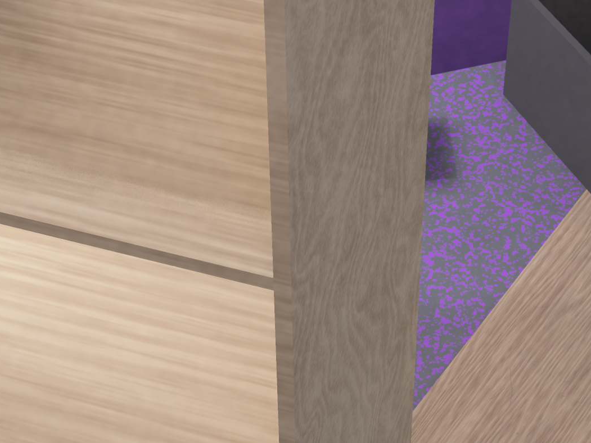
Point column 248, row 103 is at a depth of 84 cm.
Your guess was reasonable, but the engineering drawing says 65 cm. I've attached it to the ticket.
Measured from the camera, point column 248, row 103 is 65 cm away.
